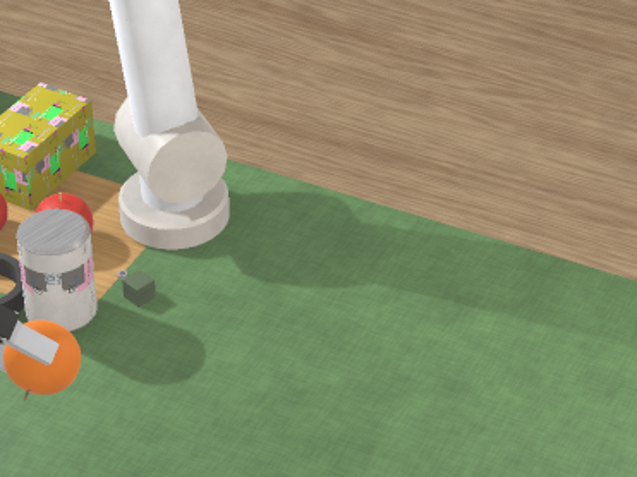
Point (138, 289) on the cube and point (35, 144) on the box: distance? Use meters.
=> Somewhere around 0.23 m.
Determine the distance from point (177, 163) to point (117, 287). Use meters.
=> Looks like 0.14 m.
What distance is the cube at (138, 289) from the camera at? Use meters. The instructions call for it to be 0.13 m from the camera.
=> It's roughly 2.46 m from the lens.
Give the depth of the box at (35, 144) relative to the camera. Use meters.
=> It's 2.57 m away.
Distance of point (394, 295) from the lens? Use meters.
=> Maybe 2.48 m.
